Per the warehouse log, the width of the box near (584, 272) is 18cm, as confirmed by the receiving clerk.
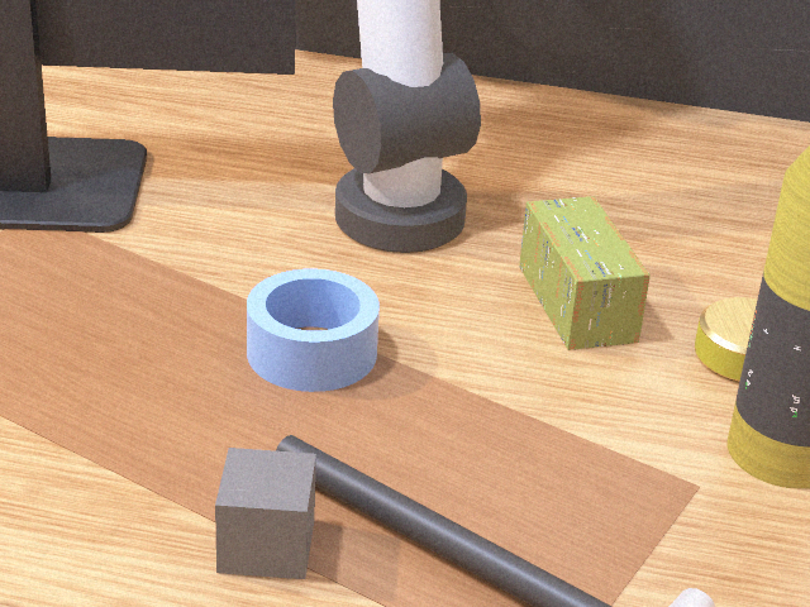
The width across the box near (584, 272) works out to 18cm.
